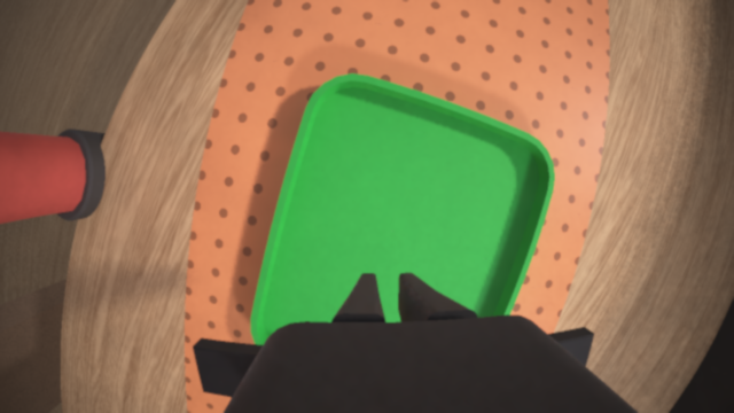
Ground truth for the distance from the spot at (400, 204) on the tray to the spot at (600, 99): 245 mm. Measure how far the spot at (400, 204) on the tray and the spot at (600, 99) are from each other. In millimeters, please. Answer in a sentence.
In the real scene, the spot at (400, 204) on the tray and the spot at (600, 99) are separated by 245 mm, point to point.
